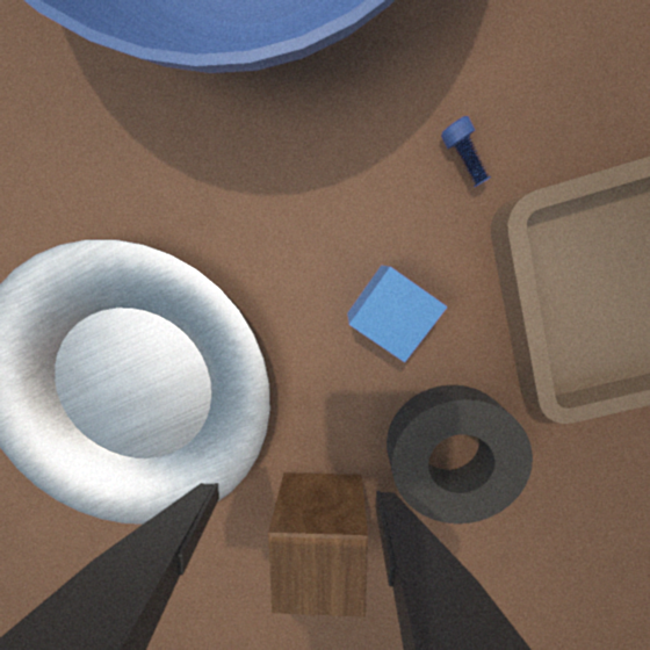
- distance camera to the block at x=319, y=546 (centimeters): 15
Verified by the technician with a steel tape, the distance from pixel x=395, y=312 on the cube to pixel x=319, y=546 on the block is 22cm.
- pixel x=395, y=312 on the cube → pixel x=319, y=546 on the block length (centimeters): 22
